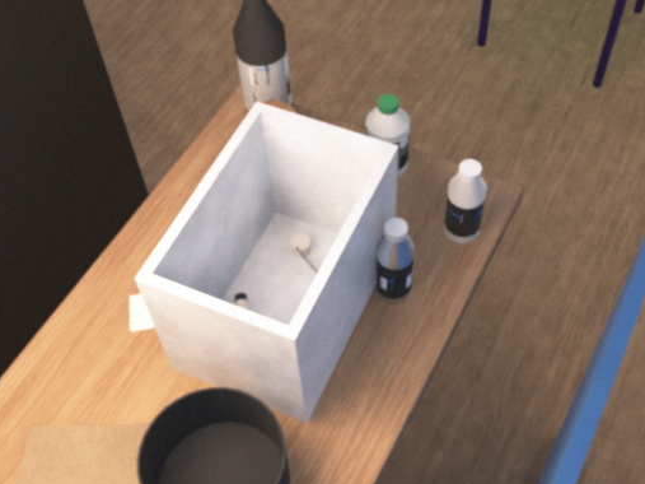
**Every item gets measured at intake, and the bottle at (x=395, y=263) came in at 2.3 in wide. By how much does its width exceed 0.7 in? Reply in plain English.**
Going by the figure you gave, it's 1.6 in.

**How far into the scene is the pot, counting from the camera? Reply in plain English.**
53 in from the camera.

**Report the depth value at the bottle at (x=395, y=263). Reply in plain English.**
The depth is 55.7 in.

